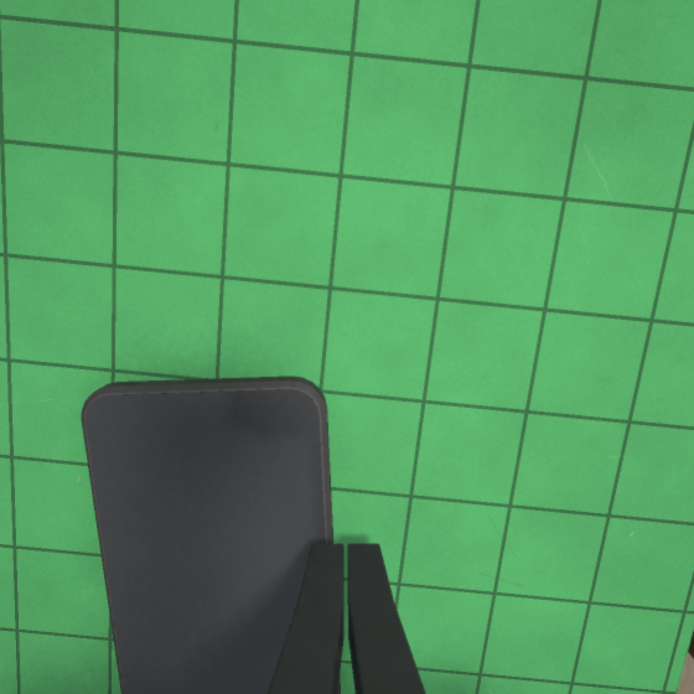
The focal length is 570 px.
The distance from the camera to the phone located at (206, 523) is 0.17 m.
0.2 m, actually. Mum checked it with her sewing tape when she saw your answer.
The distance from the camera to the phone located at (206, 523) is 0.2 m.
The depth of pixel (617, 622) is 0.218 m.
